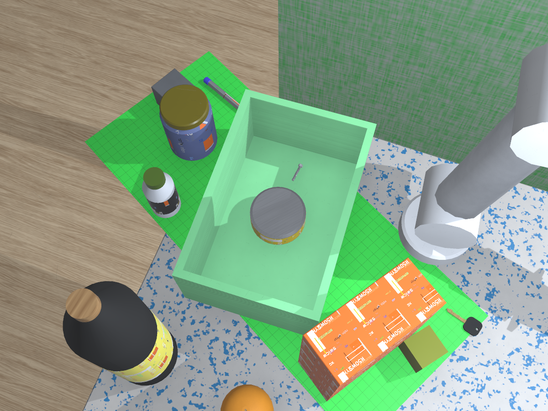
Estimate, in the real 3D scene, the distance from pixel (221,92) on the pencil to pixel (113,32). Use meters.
1.34 metres

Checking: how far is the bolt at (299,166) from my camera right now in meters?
0.973 metres

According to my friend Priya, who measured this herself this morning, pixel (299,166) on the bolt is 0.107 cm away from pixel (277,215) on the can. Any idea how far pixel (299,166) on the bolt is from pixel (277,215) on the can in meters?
It looks closer to 0.107 metres, so I'd double-check that 0.107 cm.

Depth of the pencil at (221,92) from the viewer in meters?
1.026 metres

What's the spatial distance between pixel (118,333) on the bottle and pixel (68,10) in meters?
1.917 metres

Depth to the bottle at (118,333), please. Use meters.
0.627 metres

